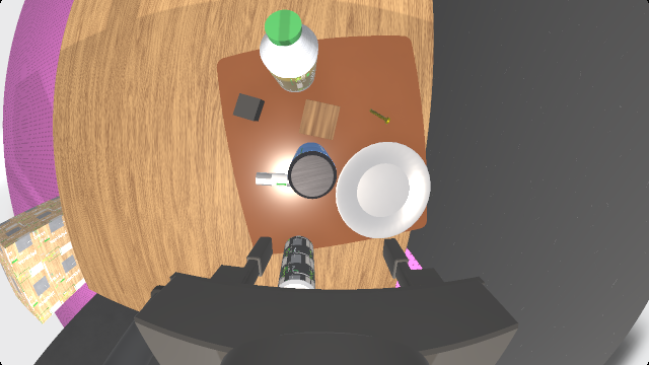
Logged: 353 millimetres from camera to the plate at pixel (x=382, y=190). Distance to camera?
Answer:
353 millimetres
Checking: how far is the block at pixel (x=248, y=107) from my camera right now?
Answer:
284 millimetres
